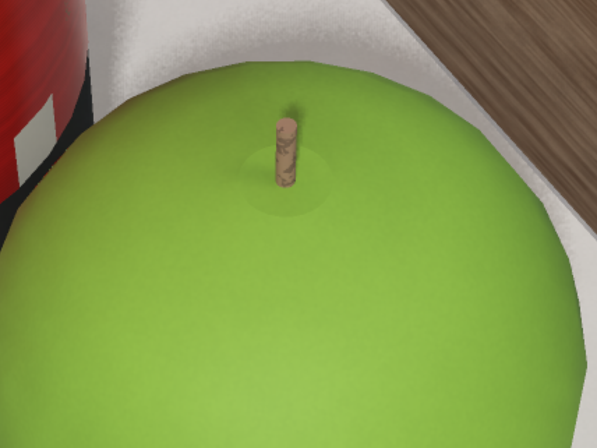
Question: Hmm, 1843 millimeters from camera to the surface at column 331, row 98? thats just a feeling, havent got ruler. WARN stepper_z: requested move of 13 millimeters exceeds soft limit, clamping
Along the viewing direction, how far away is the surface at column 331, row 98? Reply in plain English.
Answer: The depth is 299 millimeters.

